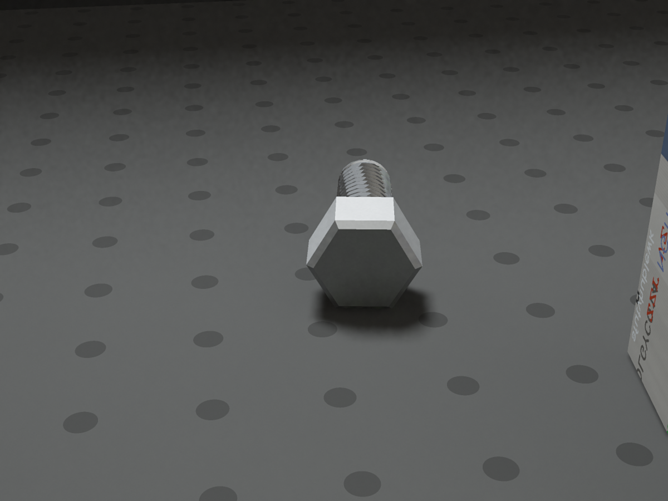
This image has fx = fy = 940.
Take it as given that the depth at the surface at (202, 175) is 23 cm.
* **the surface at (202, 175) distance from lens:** 23 cm
